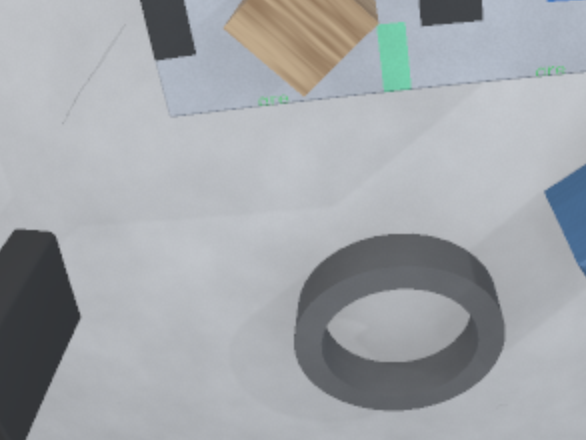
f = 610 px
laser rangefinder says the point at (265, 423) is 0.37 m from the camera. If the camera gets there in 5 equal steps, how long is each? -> 0.074 m
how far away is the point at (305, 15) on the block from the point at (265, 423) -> 0.292 m
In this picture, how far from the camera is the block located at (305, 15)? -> 0.139 m
